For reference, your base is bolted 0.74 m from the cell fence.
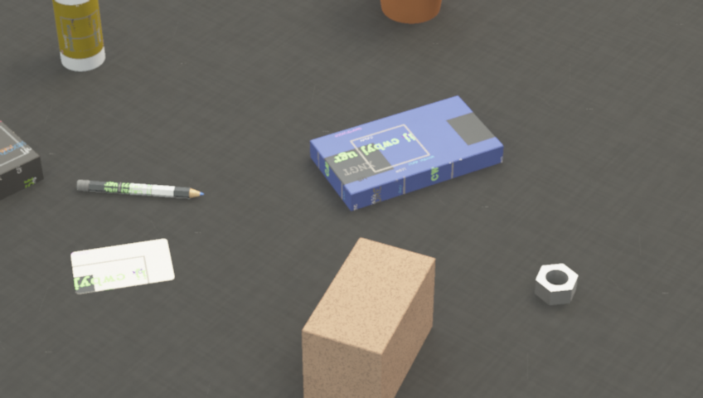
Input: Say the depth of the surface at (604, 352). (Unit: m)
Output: 1.29 m
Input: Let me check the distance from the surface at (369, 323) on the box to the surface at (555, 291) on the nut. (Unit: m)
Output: 0.2 m
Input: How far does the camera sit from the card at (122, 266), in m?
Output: 1.37 m
